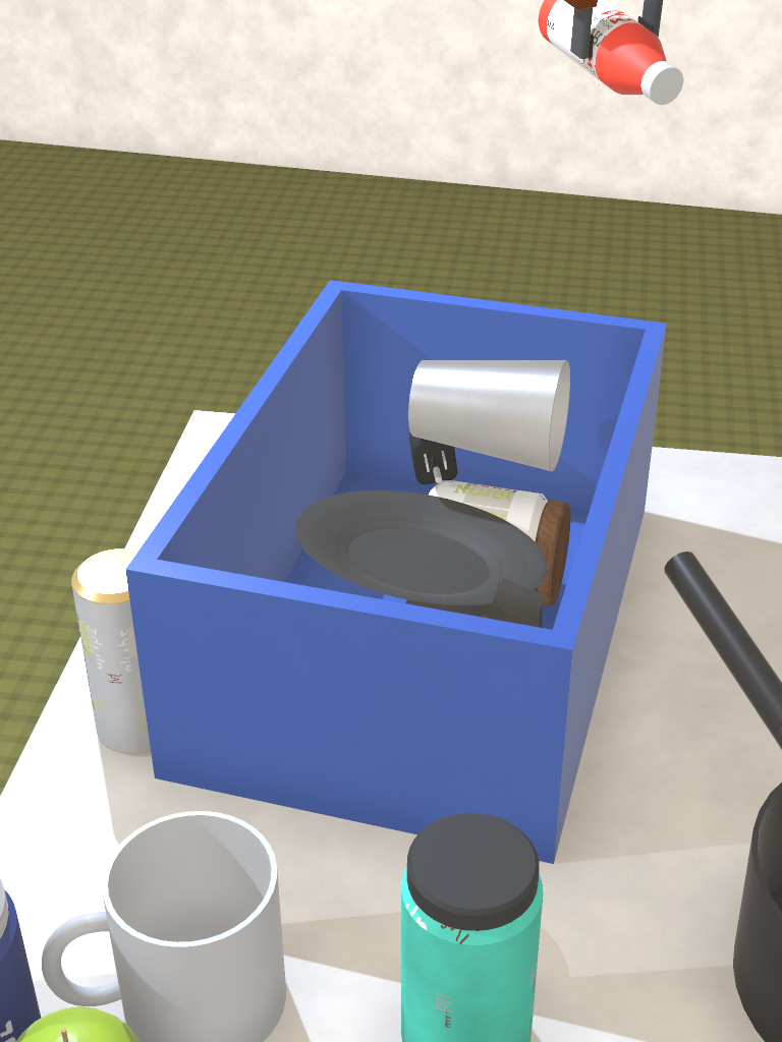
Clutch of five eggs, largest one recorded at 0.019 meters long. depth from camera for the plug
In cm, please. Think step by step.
Real size ≈ 3.0 cm
Opposite edges: (413, 460), (454, 454)
Apparent size = √((454 - 413)² + (460 - 454)²) = 41 px
Focal length ≈ 1480 px
Depth = focal length × real size / apparent size = 1480 × 3.0 / 41 = 108.3 cm
